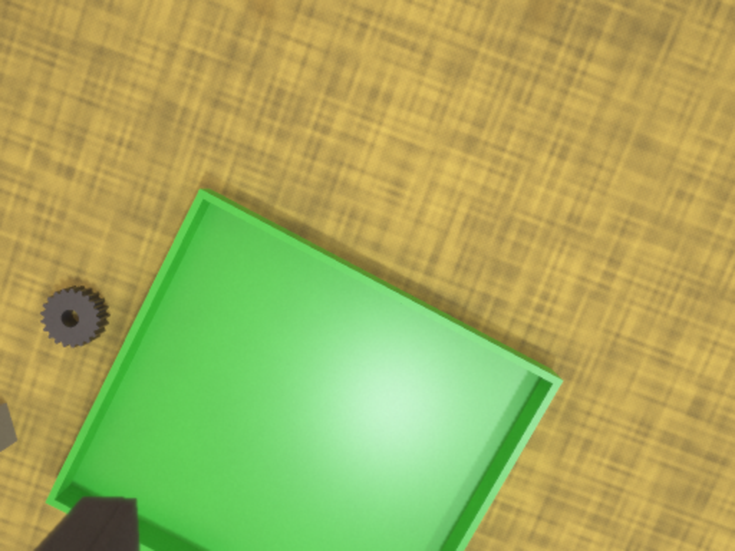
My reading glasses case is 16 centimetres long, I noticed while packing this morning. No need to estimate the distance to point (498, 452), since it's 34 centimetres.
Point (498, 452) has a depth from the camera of 34 centimetres.
